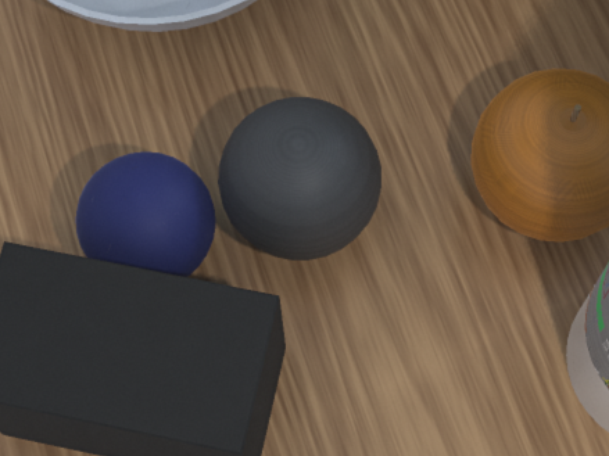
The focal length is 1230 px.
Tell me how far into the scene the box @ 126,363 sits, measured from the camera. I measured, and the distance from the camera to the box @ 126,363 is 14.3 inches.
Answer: 14.3 inches
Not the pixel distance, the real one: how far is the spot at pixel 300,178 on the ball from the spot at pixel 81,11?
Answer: 4.1 inches
